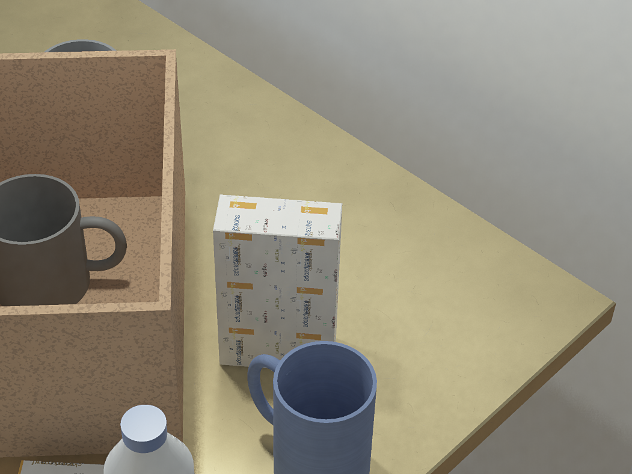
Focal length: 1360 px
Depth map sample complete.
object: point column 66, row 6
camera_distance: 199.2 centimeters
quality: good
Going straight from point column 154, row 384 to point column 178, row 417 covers 6 centimeters.
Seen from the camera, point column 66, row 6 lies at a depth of 199.2 centimeters.
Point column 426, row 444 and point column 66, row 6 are 91.7 centimeters apart.
